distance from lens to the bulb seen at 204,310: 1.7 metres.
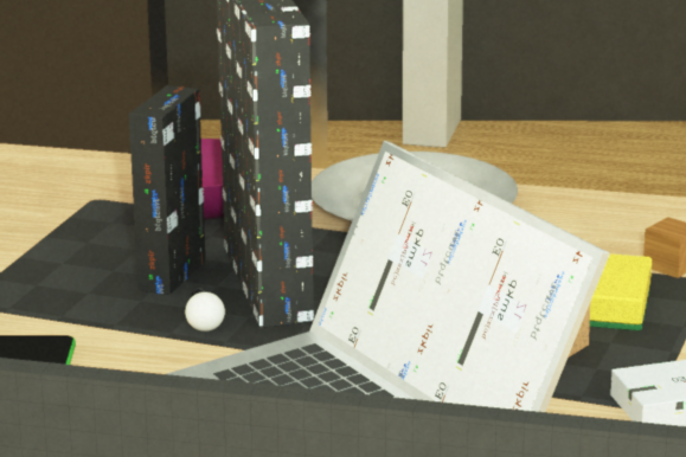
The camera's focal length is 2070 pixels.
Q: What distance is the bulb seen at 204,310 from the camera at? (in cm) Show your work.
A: Distance ~ 170.0 cm (given)
Answer: 170.0 cm
